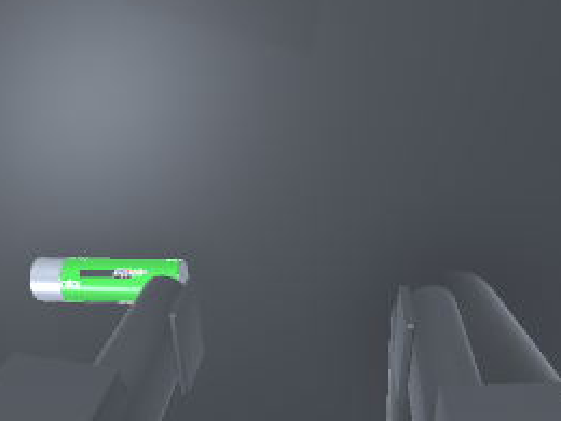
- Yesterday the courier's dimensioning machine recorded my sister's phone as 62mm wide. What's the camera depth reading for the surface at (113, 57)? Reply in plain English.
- Its depth is about 186mm.
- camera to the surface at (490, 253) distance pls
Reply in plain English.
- Depth: 207mm.
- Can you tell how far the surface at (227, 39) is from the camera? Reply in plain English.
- Roughly 181mm from the viewpoint.
